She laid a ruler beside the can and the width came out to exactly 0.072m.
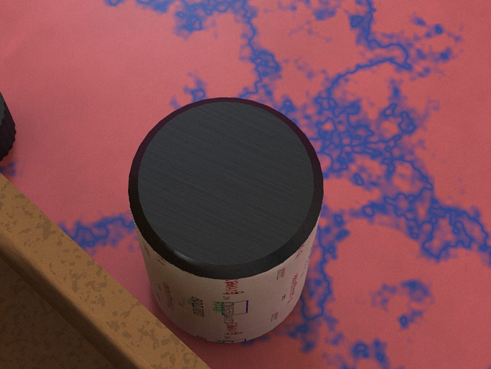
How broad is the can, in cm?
7.2 centimeters
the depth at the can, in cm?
37.1 centimeters
